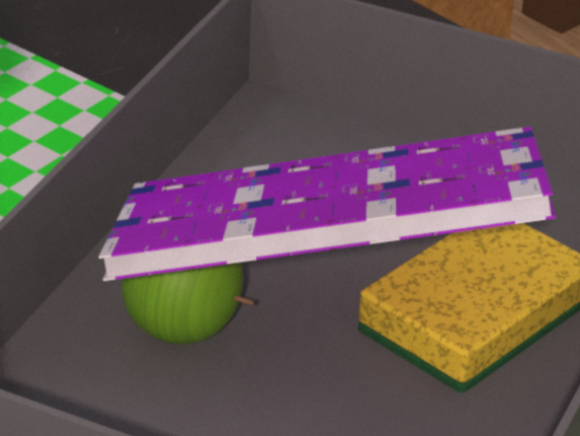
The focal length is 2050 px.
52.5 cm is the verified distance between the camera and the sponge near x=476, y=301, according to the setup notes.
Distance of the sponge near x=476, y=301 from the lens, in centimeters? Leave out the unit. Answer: 52.5
